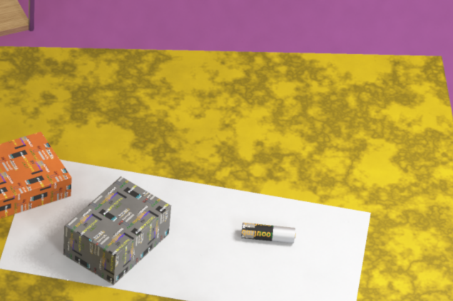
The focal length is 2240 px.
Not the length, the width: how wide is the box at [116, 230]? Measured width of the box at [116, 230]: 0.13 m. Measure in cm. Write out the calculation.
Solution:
Real size = 13.0 cm, as given
There's nothing to calculate: the width is 13.0 cm.
